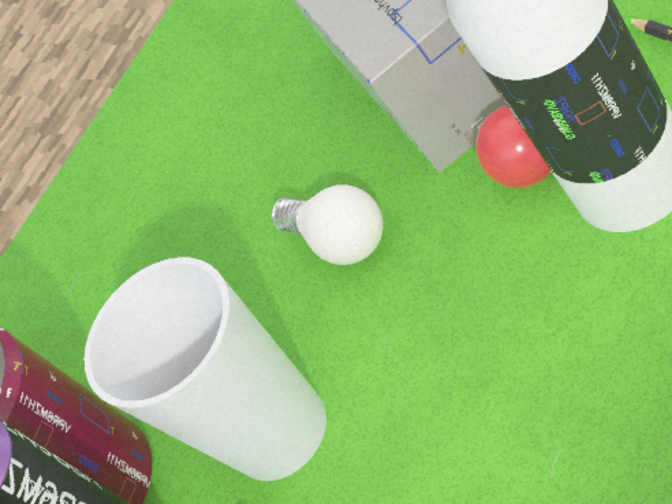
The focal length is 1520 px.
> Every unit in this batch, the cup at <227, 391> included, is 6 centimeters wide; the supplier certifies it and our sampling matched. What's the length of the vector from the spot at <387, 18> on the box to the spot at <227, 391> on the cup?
19 centimeters.
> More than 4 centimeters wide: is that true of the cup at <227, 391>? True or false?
True.
